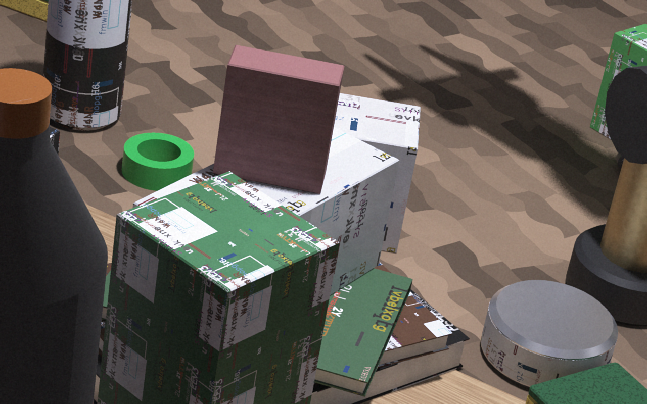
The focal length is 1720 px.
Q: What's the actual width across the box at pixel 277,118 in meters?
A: 0.066
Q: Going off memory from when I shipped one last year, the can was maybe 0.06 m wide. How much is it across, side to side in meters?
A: 0.087
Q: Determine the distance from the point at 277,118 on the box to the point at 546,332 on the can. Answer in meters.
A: 0.236
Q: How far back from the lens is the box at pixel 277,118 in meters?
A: 0.988
